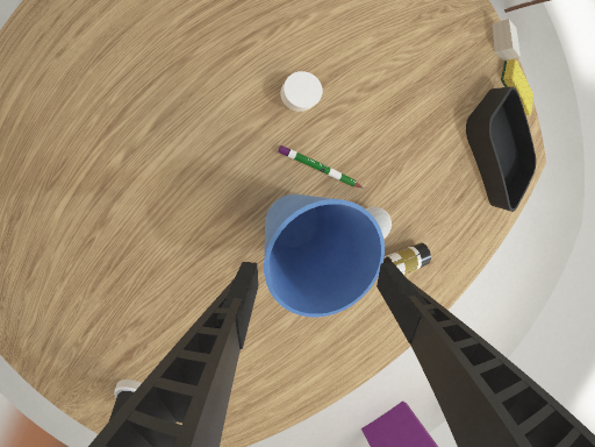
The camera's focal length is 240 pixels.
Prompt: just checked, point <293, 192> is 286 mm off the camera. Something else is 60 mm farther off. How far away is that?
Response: 346 mm

